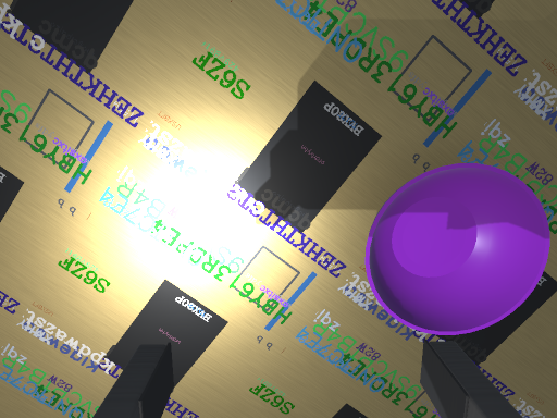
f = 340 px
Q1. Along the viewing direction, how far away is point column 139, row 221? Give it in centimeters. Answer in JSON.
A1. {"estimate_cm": 27.9}

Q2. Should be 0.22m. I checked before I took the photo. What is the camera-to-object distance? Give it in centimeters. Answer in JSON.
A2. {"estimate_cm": 22}

